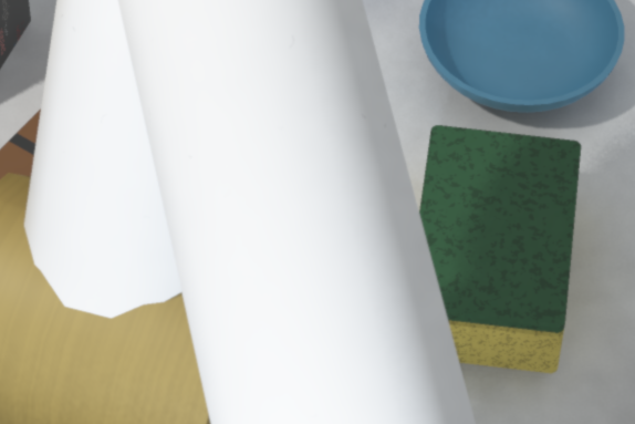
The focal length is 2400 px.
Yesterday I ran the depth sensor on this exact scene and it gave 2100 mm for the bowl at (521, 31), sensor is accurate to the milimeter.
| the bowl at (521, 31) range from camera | 2100 mm |
